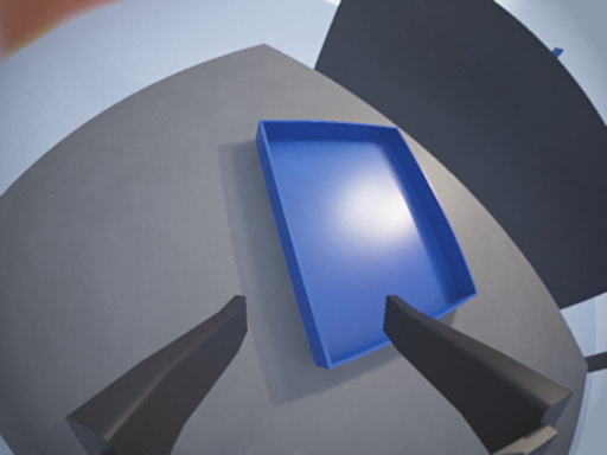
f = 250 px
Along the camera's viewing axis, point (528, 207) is 0.541 m out.
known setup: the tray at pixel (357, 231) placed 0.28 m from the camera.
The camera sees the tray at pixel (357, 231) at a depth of 0.28 m.
